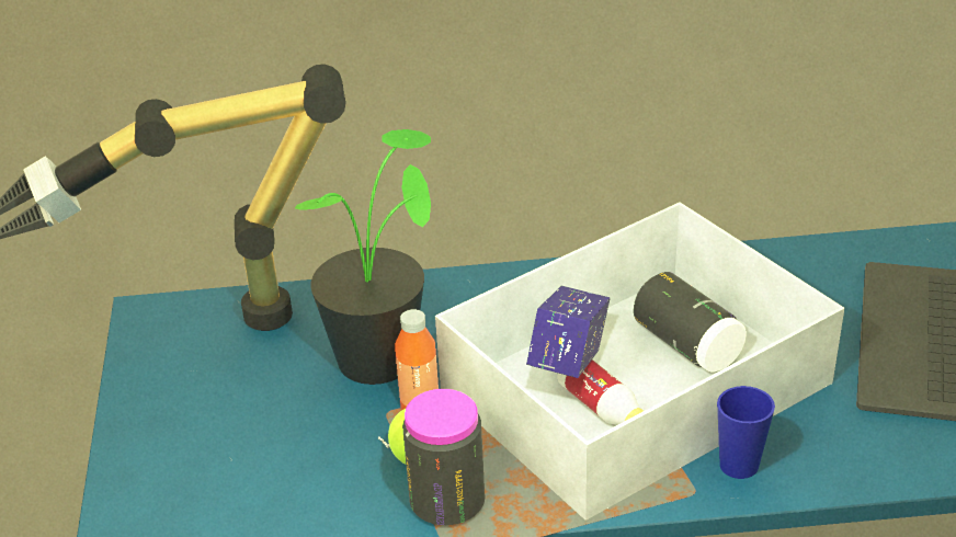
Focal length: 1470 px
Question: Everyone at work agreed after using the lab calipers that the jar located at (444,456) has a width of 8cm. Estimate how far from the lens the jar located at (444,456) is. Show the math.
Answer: Physical size ≈ 8.0 cm, as given
Edge pixels: (406, 459), (481, 454)
Size in pixels = sqrt((481 - 406)^2 + (459 - 454)^2) = 75 px
Depth = focal length * physical size / size in pixels = 1470 * 8.0 / 75 = 156.8 cm
